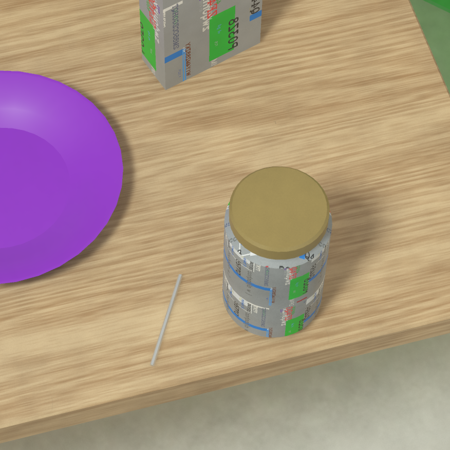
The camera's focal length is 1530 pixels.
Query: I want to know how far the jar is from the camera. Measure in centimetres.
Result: Maybe 106.4 centimeters.
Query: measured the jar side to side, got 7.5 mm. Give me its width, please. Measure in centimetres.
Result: It looks closer to 7.5 centimeters, so I'd double-check that 7.5 mm.
